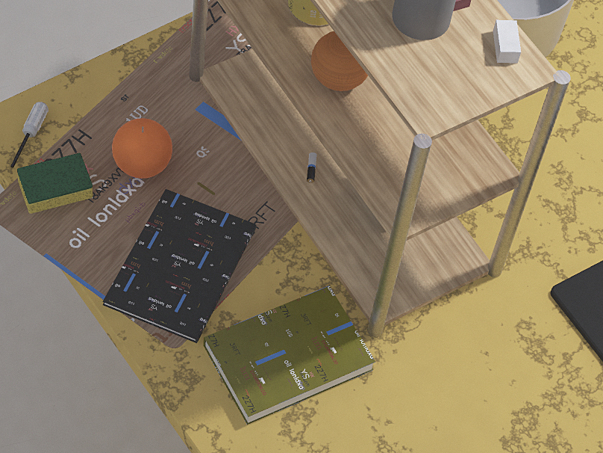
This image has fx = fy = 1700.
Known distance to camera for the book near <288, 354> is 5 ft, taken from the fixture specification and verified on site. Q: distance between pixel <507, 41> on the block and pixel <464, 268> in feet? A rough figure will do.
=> 1 ft
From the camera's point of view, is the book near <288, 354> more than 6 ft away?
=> no
